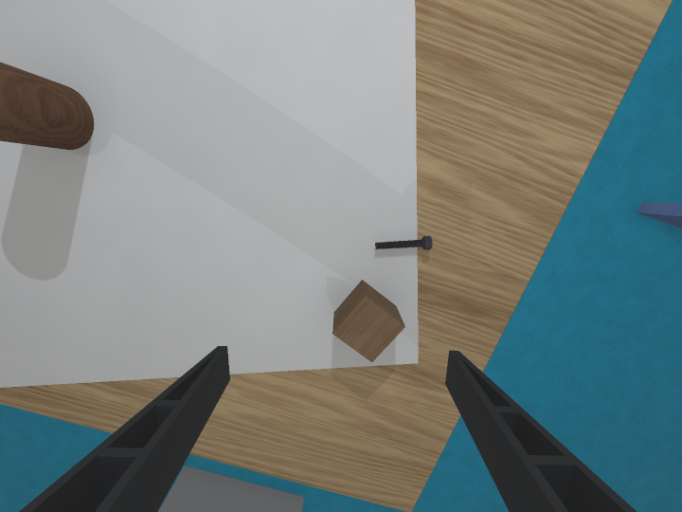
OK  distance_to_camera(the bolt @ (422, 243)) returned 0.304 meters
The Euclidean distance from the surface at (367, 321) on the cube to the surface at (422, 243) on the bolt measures 0.101 meters.
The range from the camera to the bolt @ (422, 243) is 0.304 meters.
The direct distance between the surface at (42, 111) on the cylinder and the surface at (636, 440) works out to 2.82 meters.
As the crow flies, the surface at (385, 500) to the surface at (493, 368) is 1.513 meters.
